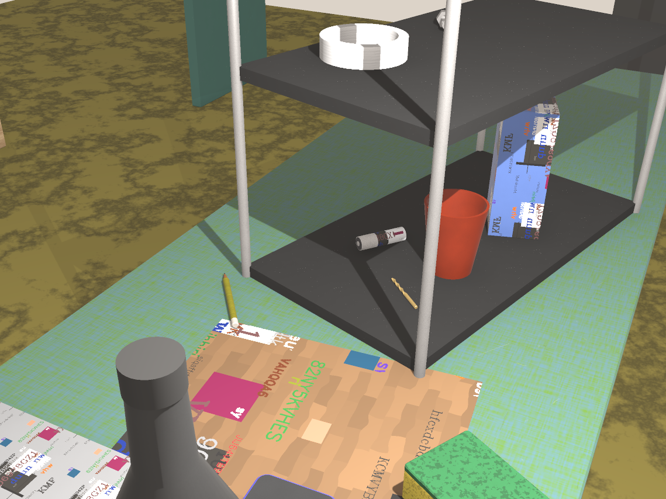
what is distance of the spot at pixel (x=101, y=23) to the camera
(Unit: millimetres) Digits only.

5126

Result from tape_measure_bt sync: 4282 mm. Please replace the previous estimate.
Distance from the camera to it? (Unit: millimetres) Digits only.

4282

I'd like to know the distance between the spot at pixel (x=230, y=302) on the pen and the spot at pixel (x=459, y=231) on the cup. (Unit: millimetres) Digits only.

231

